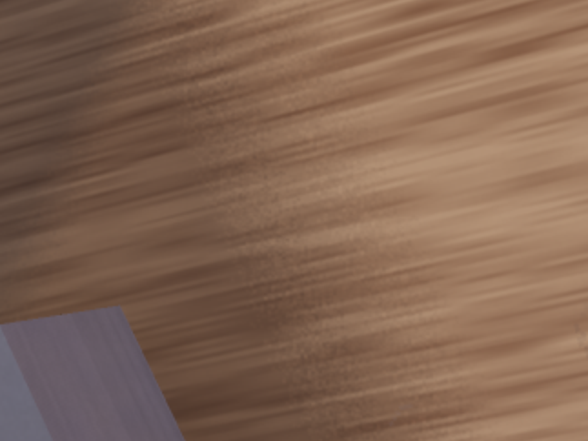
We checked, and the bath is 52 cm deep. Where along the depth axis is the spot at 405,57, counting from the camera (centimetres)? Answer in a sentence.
The distance from the camera to the spot at 405,57 is 16.9 cm.

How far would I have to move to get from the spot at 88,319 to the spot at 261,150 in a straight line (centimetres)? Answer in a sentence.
A string stretched from the spot at 88,319 to the spot at 261,150 would measure 3.5 cm.

